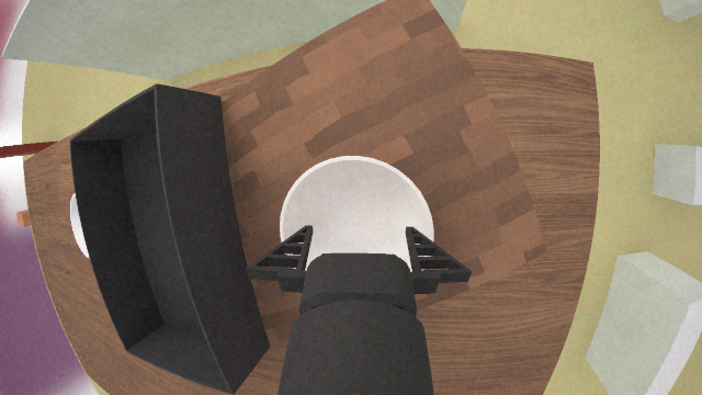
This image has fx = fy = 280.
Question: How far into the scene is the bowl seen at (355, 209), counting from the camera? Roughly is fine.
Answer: 23 centimetres

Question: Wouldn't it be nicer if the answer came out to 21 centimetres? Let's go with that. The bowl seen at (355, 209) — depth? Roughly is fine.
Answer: 23 centimetres

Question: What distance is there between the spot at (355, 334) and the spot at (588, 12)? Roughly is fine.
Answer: 136 centimetres

